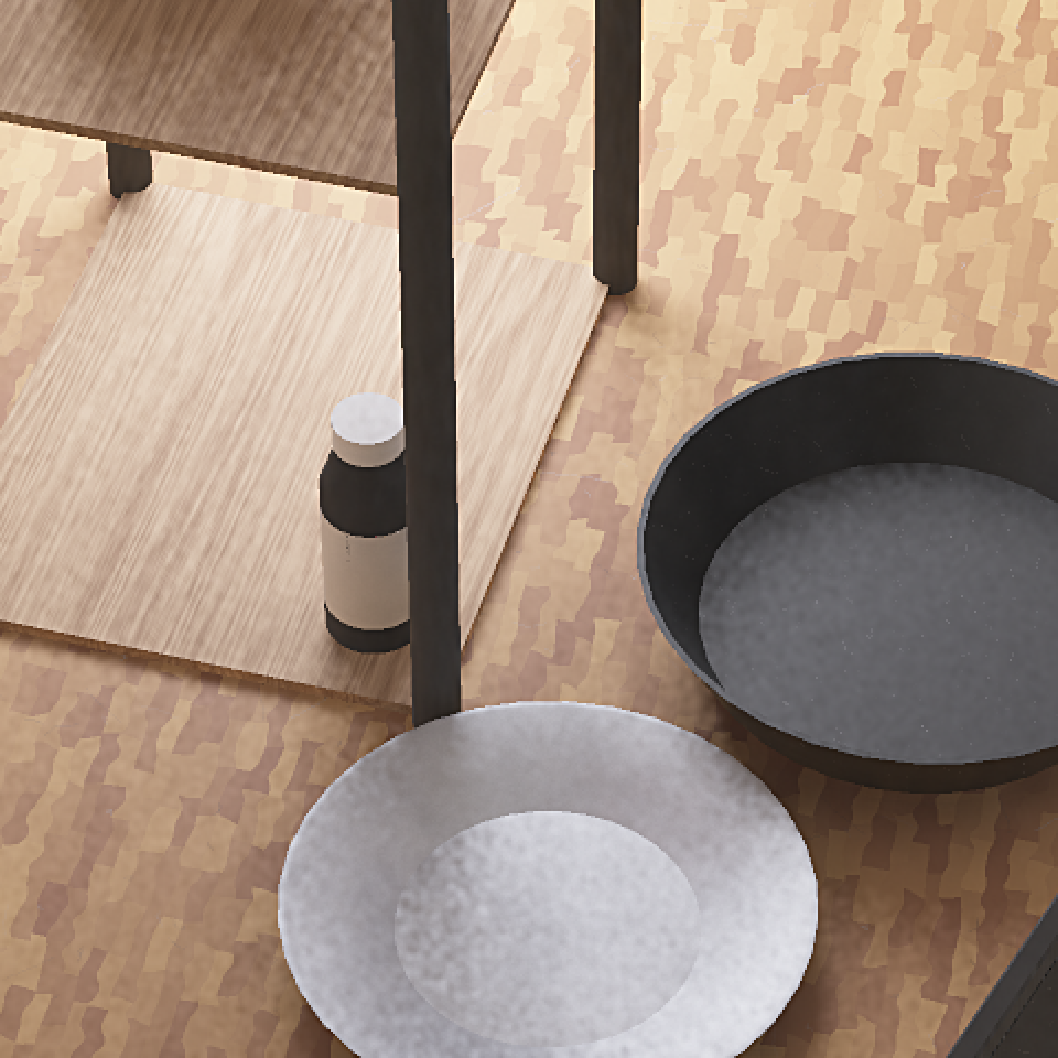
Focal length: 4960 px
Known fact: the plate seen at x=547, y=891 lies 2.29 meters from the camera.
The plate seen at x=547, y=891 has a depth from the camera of 2.29 meters.
